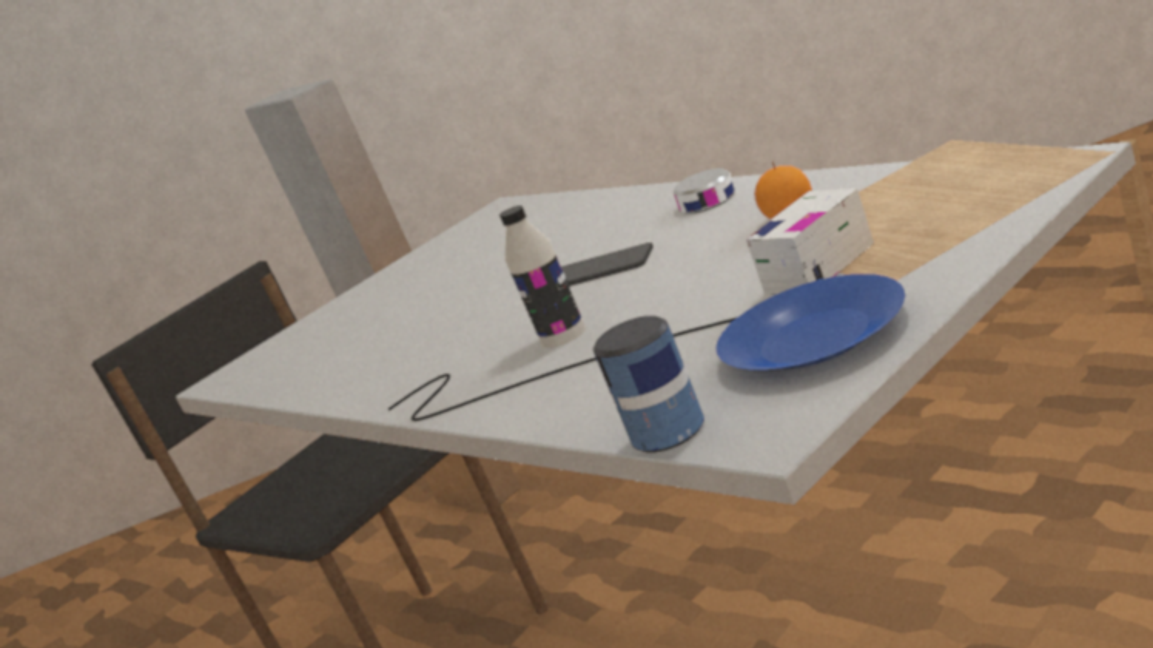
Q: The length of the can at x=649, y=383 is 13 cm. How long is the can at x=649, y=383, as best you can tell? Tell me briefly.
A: Based on your figure, 13 cm.
